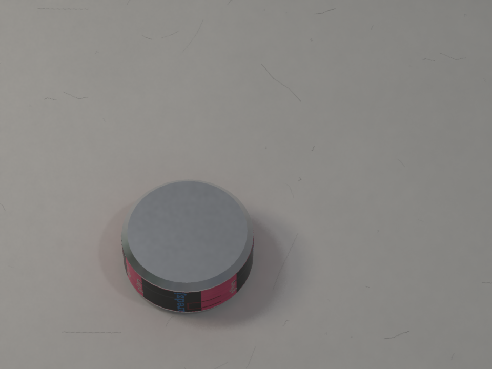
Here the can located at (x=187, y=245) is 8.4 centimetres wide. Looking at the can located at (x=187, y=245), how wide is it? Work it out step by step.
Real size = 8.4 cm (from the question)
So the width is 8.4 cm.
